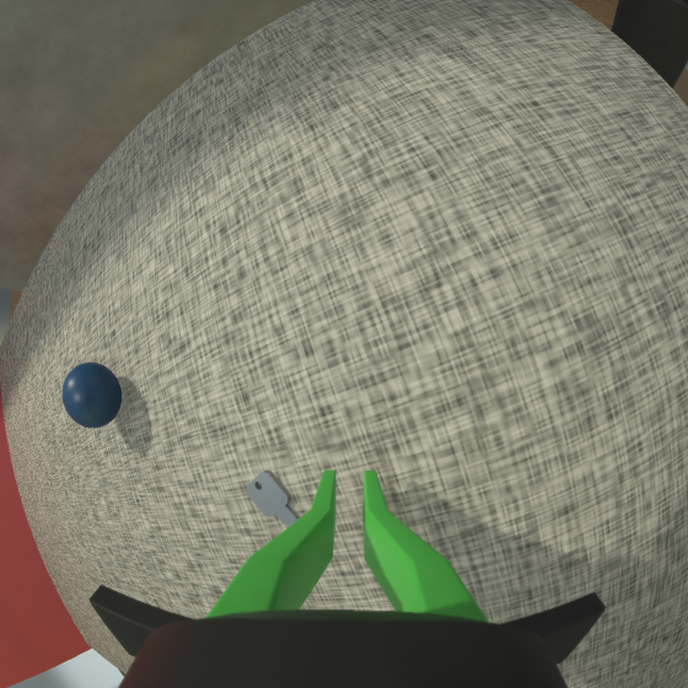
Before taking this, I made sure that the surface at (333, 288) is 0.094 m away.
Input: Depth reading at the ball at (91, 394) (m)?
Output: 0.105 m.
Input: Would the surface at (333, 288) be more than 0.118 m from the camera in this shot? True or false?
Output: false
